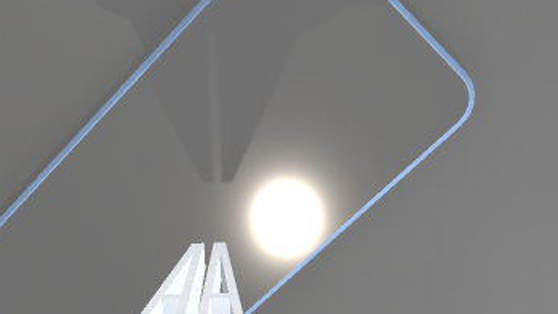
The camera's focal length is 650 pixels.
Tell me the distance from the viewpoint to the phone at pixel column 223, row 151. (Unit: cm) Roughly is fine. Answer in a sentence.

The camera is separated from the phone at pixel column 223, row 151 by 19 centimeters.

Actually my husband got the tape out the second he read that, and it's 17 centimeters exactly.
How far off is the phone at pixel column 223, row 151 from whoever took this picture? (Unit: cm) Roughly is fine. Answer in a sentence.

The depth at the phone at pixel column 223, row 151 is 17 centimeters.

